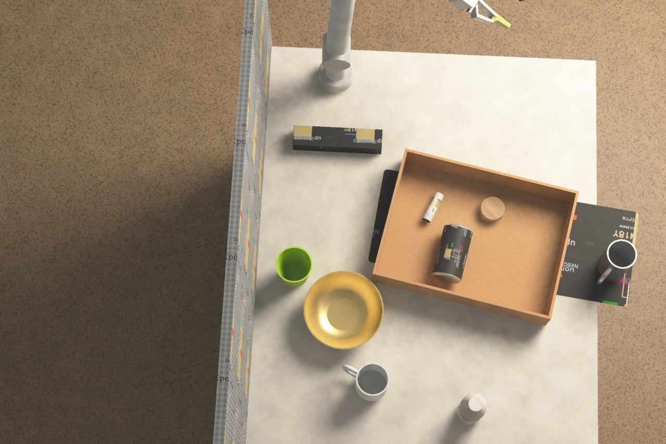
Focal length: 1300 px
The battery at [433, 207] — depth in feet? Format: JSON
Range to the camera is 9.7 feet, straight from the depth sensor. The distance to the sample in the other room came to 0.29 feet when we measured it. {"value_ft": 9.7}
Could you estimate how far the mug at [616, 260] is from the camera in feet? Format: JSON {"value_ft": 9.7}
